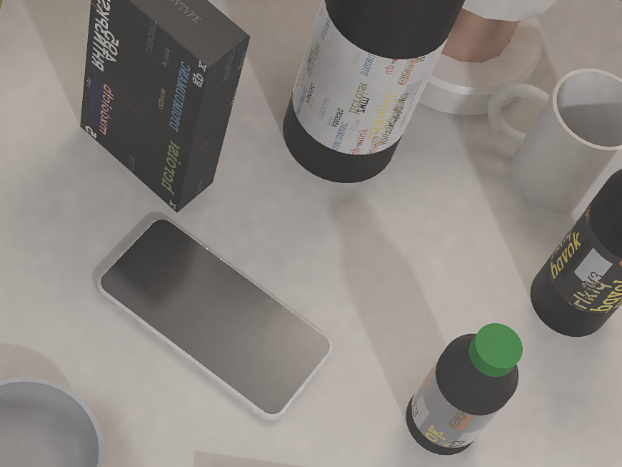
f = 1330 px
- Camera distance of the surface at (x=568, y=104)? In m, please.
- The camera is 1.008 m from the surface at (x=568, y=104).
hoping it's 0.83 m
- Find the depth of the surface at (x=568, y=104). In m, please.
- The depth is 1.008 m.
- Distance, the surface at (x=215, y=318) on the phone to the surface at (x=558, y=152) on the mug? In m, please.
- The distance is about 0.275 m.
